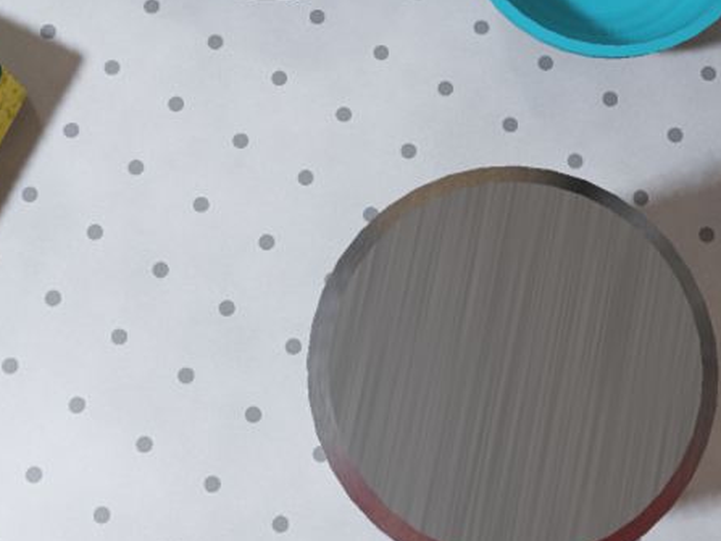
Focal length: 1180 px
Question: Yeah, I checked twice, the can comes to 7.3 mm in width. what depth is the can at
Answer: 20.7 centimeters.

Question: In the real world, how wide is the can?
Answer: Roughly 7.3 centimeters. The 7.3 mm figure must have the wrong number or unit.

